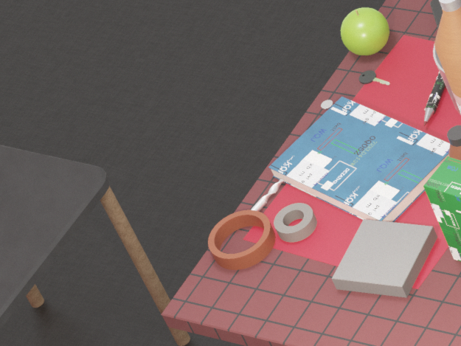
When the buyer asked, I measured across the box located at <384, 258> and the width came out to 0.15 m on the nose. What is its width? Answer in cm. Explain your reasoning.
Physical span = 15.0 cm, as given
There's nothing to calculate: the width is 15.0 cm.
